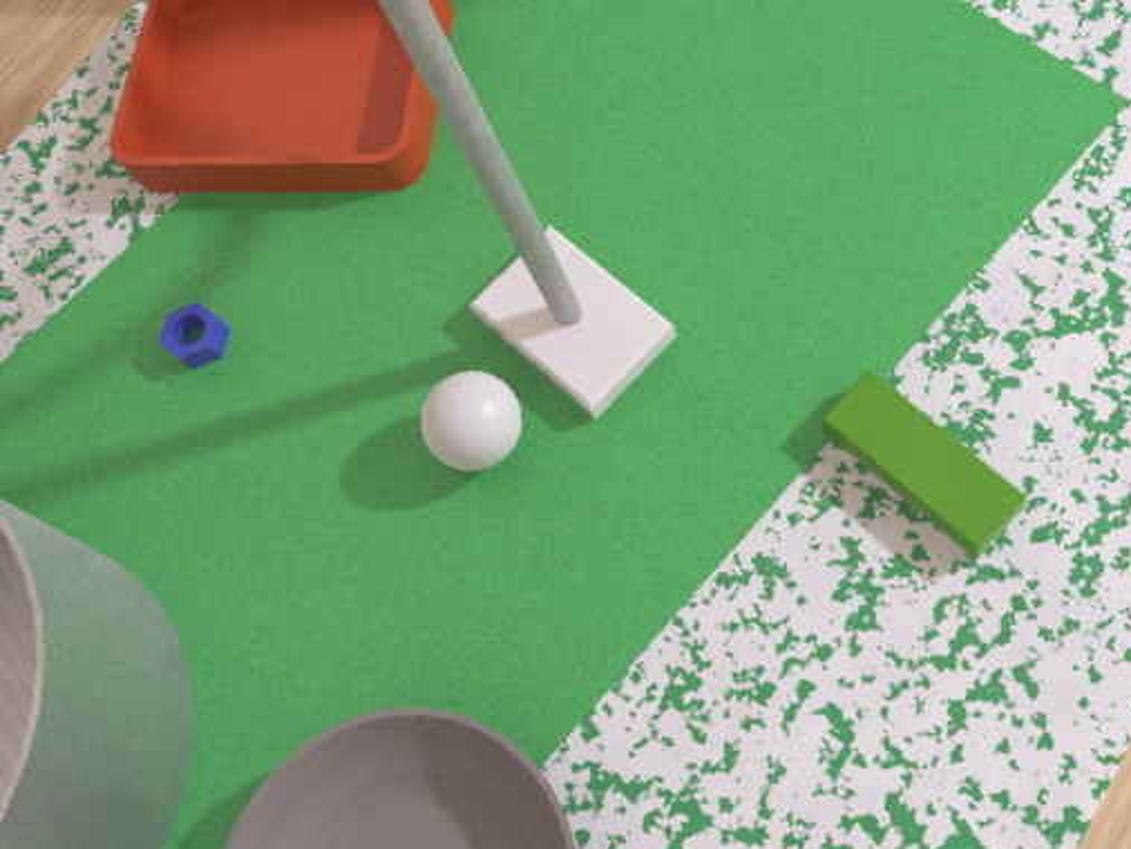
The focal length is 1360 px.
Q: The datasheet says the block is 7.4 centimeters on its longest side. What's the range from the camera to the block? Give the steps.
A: Physical size ≈ 7.4 cm (from the question)
Endpoints: (845, 396), (1002, 529)
Apparent size = √((1002 − 845)² + (529 − 396)²) = 206 px
Distance = focal length × physical size / apparent size = 1360 × 7.4 / 206 = 48.9 cm
